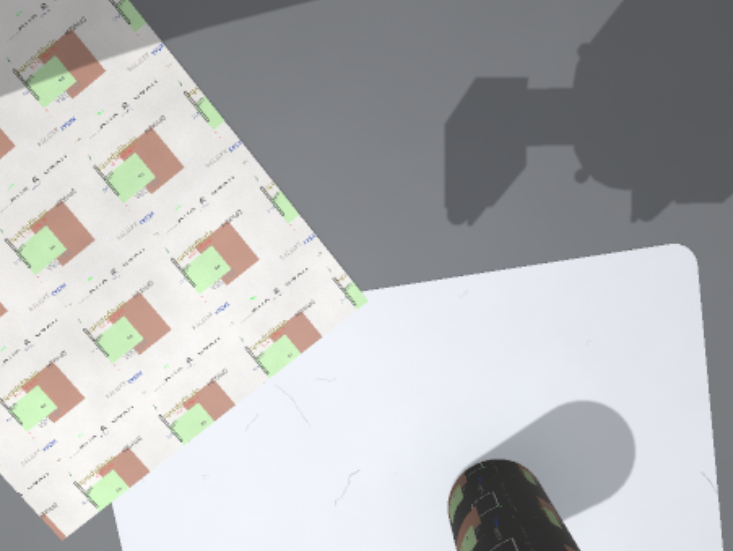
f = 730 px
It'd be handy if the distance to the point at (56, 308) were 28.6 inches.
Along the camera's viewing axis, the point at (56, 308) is 15.1 inches out.
